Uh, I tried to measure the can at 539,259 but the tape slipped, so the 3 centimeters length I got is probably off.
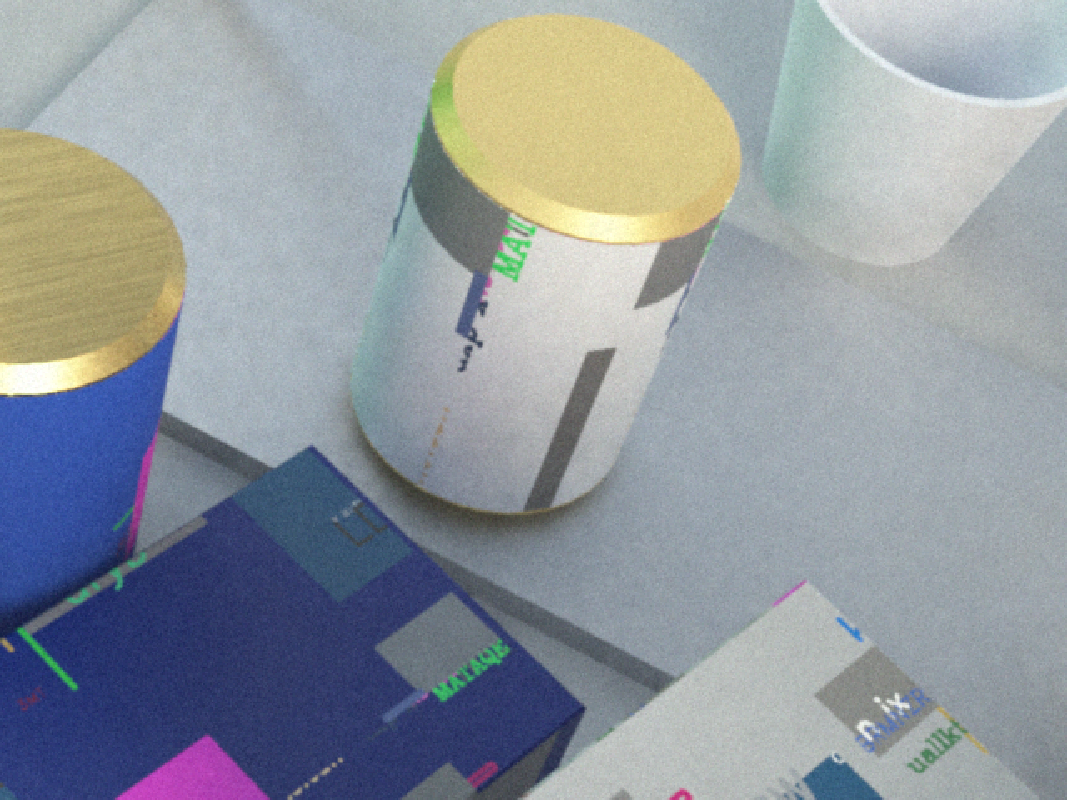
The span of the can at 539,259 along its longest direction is 13 centimeters.
